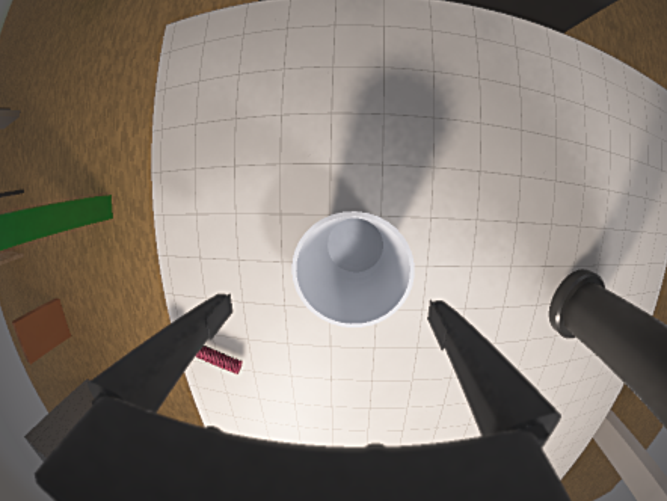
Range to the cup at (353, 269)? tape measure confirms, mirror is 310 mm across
278 mm.
